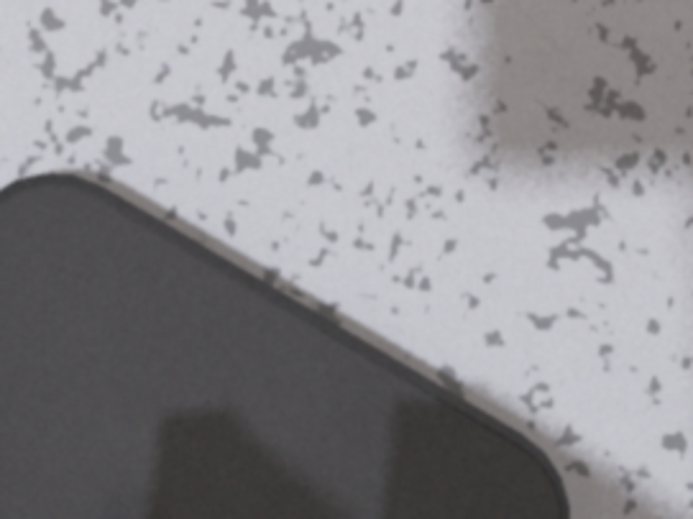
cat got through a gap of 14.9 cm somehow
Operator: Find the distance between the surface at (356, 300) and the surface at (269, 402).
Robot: Approximately 1.9 cm
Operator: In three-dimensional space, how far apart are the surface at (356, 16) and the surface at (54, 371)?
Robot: Approximately 5.7 cm
